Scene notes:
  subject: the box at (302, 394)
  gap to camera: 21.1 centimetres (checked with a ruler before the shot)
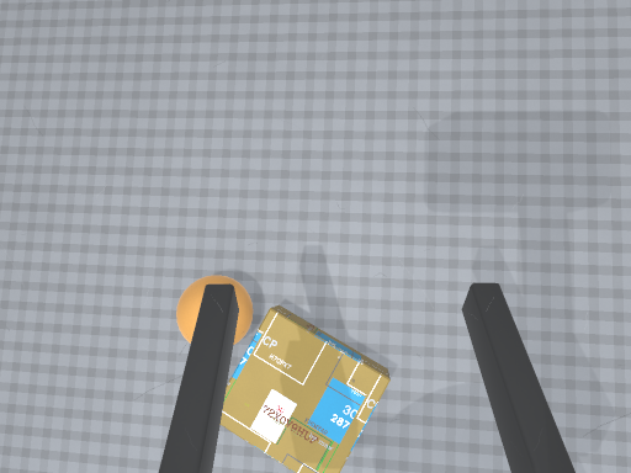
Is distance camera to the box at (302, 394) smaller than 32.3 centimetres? Yes.
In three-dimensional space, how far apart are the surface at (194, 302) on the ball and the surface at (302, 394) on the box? 7.1 centimetres.
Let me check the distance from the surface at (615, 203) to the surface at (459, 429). 14.8 centimetres.
